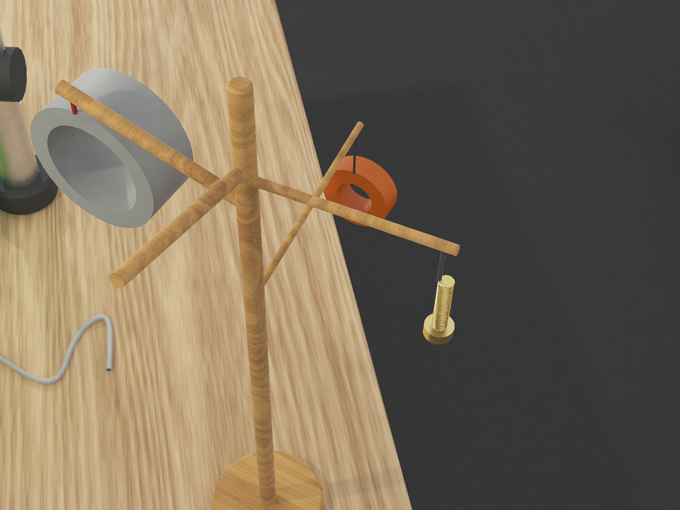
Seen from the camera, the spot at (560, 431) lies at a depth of 1.878 m.
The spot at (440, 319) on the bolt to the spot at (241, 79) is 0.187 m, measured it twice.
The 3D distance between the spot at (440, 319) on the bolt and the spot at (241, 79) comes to 0.187 m.
